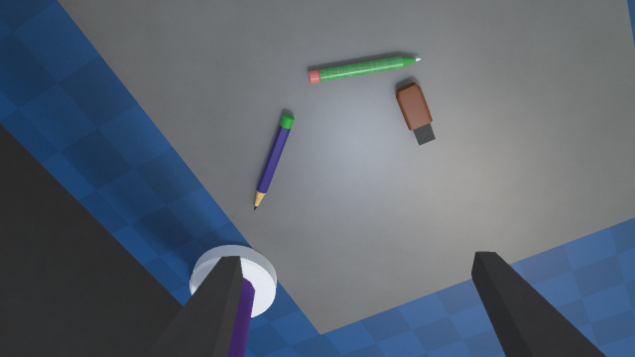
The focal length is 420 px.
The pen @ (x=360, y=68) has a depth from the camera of 33.7 centimetres.
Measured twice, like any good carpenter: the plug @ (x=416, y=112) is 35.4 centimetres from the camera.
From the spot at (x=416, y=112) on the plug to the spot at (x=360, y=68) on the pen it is 6 centimetres.
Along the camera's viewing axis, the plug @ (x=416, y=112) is 35.4 centimetres out.
